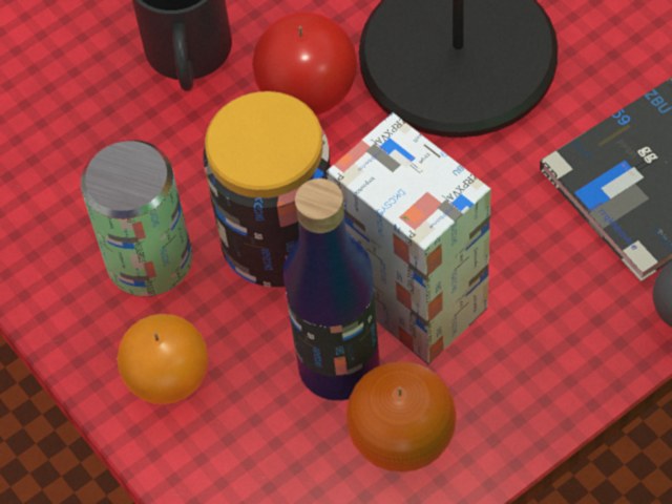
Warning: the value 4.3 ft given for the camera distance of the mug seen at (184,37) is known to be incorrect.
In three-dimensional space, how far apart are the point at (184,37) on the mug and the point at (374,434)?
1.2 ft.
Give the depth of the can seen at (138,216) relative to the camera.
4.4 ft.
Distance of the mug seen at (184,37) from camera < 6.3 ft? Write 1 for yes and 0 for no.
1
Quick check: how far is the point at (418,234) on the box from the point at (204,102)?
1.1 ft.
